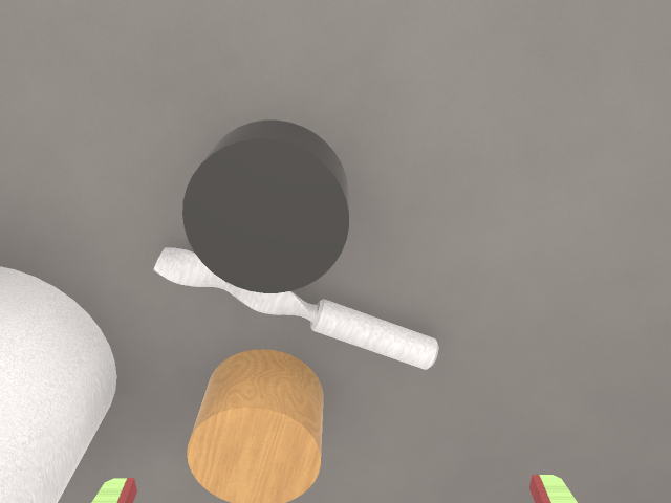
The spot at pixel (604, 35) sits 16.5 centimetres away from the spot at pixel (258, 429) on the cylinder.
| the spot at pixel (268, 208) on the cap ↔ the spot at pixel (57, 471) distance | 10.6 centimetres. |
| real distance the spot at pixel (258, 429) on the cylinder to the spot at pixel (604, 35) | 16.5 centimetres. |
